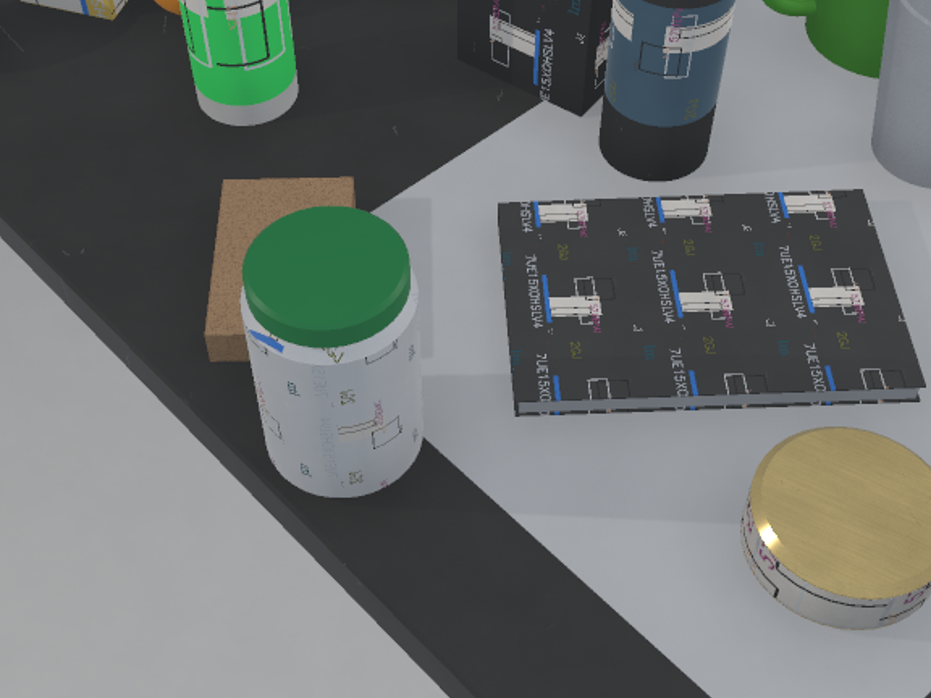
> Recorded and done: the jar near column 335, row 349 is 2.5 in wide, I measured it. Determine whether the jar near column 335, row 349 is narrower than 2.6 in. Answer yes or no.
yes
